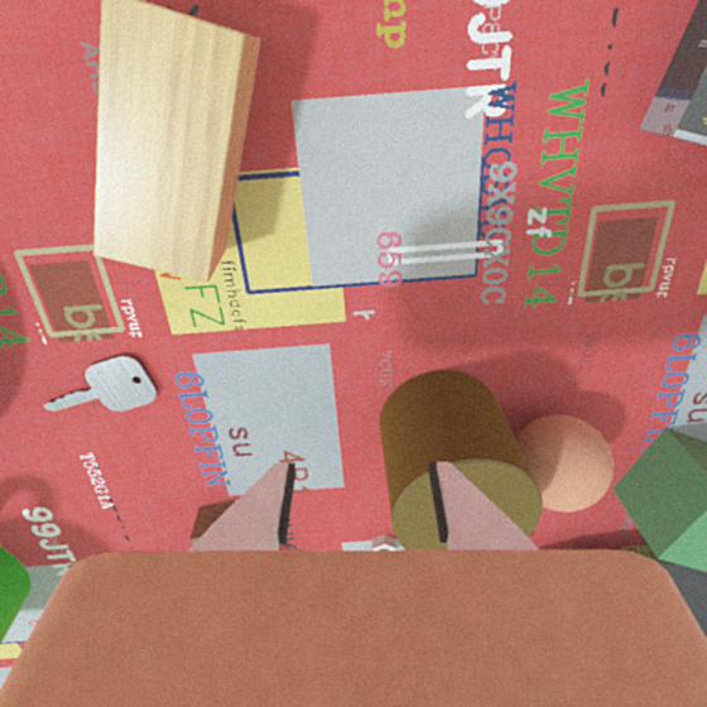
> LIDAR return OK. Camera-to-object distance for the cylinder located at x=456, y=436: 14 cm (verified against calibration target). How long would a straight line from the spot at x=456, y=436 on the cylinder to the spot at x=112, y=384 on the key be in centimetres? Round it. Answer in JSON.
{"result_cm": 11}
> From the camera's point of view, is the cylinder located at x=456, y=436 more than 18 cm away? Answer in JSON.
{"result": false}
